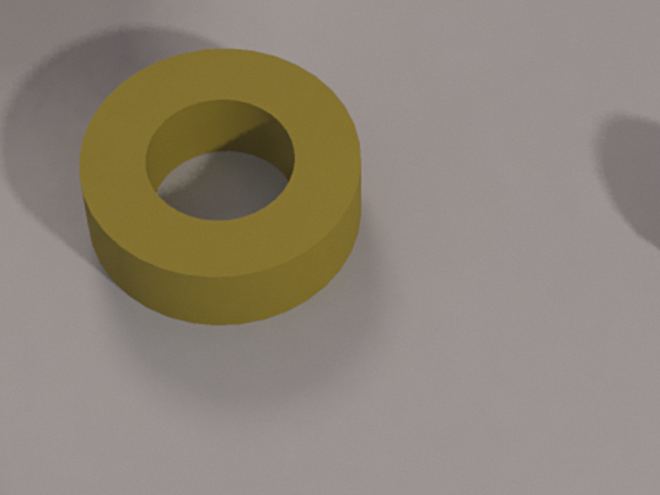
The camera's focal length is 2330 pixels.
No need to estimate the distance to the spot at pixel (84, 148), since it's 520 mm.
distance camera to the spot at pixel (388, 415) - 504 mm
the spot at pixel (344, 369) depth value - 510 mm
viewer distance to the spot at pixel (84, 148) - 520 mm
